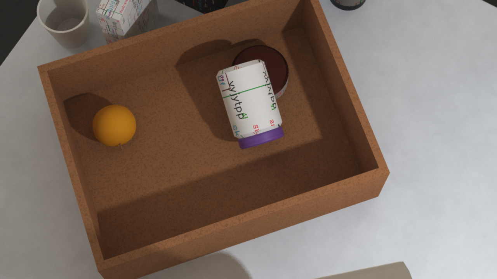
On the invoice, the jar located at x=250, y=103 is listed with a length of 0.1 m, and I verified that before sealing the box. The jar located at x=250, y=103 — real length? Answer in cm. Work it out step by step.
True size = 10.0 cm (your figure)
So the length is 10.0 cm.
